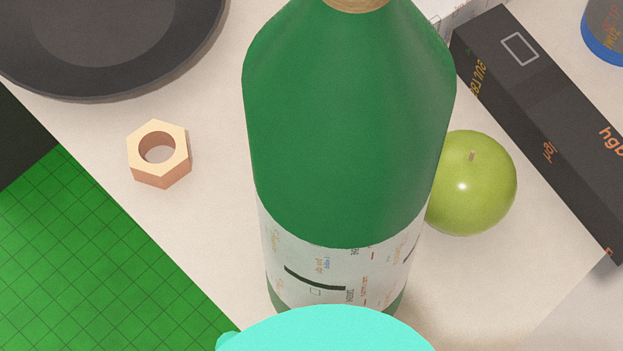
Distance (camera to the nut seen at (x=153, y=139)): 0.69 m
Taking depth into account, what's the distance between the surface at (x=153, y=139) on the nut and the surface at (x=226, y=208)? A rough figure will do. I get 0.08 m.
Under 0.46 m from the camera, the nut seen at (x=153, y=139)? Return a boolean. False
